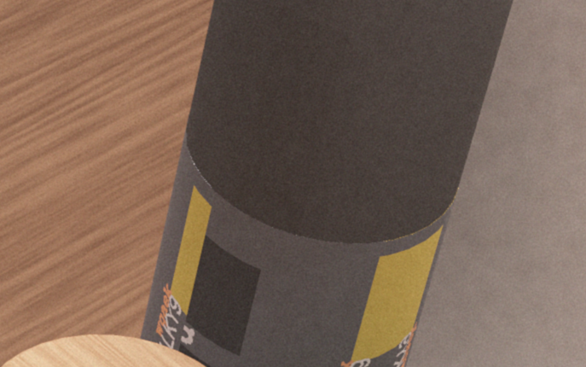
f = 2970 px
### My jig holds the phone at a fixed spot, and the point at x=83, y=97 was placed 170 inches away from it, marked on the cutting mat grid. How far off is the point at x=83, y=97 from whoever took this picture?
170 inches

